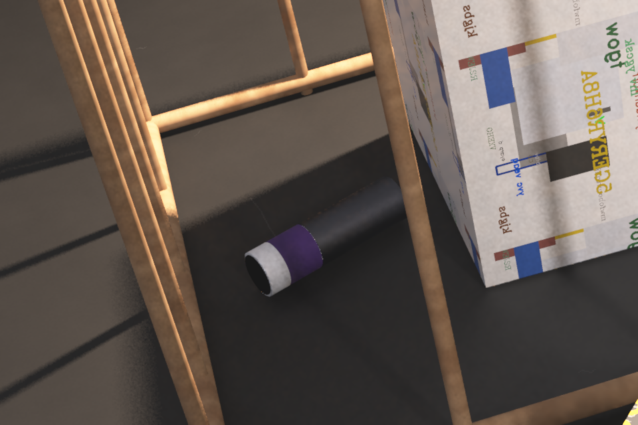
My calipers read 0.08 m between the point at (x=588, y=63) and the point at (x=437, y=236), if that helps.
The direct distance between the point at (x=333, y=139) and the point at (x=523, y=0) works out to 0.141 m.
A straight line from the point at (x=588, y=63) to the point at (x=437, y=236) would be 0.08 m long.
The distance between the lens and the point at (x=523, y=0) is 0.342 m.
